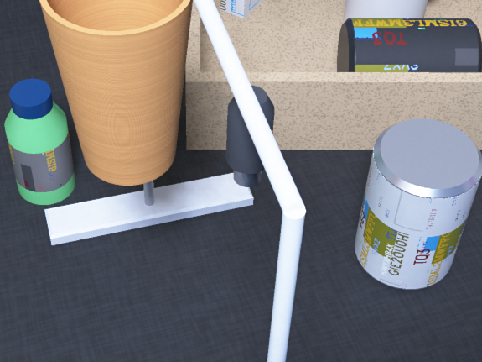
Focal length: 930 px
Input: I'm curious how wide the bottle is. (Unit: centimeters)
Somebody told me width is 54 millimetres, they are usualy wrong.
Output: About 4.4 cm.
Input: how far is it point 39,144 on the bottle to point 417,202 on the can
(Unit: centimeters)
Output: About 27.6 cm.
